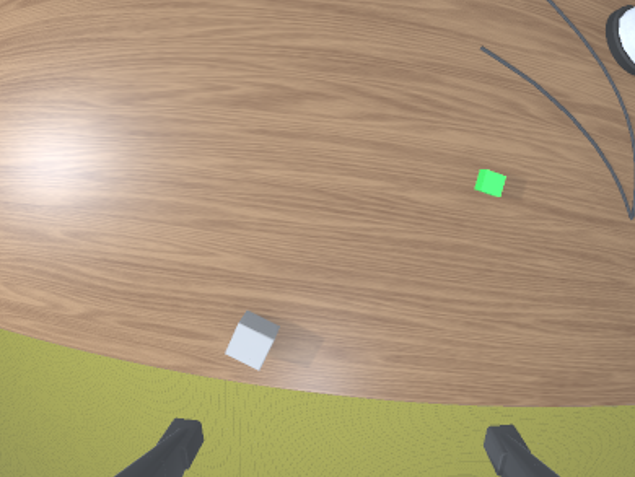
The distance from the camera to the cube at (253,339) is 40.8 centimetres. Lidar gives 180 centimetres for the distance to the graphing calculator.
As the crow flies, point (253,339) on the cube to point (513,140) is 34.3 centimetres.
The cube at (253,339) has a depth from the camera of 40.8 centimetres.
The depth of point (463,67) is 38.9 centimetres.
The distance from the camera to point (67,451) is 144.8 centimetres.
